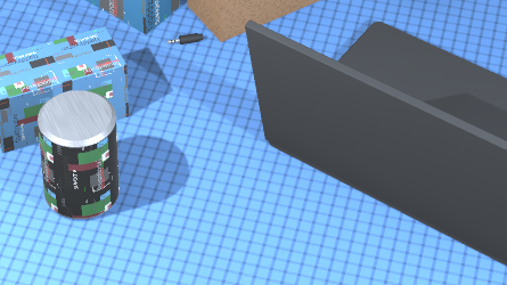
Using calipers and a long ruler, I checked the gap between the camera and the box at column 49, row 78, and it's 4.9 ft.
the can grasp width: 0.2 ft
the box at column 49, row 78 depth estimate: 4.9 ft
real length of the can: 0.4 ft
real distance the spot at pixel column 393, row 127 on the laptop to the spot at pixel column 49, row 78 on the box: 1.1 ft
